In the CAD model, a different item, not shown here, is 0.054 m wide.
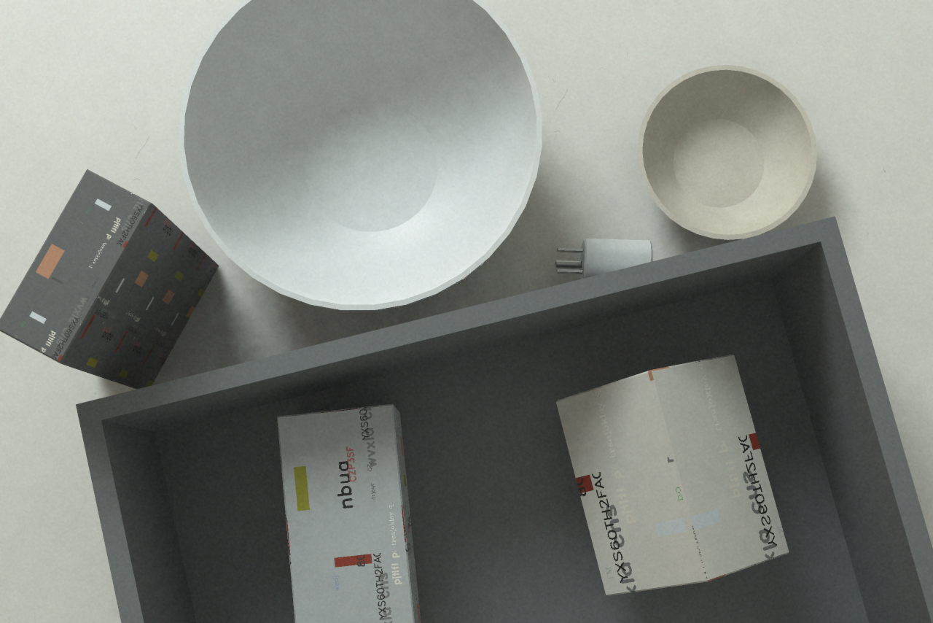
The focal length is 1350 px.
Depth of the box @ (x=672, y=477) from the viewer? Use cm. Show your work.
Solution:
Physical size ≈ 10.1 cm
Edges: (582, 502), (761, 452)
Size in the image = √((761 - 582)² + (502 - 452)²) = 186 px
Distance = focal length × physical size / size in the image = 1350 × 10.1 / 186 = 73.3 cm
